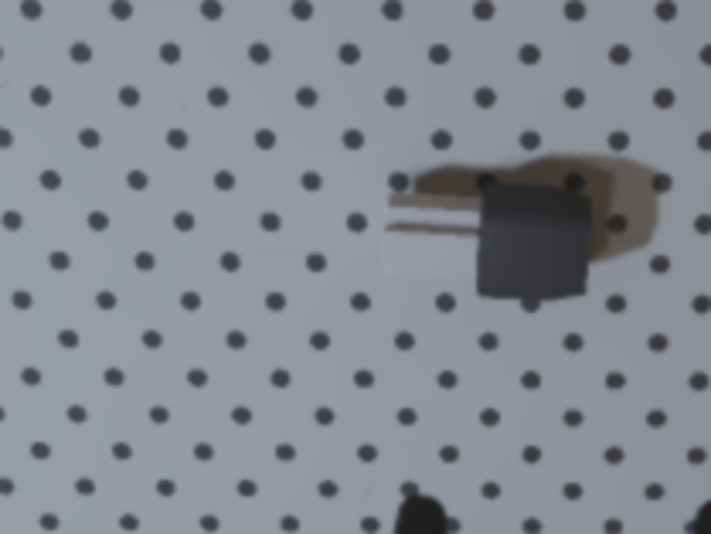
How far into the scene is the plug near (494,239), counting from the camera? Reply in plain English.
Around 237 mm.
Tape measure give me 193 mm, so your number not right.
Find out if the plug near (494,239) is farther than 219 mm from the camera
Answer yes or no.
No
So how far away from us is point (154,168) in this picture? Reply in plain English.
The depth is 208 mm.
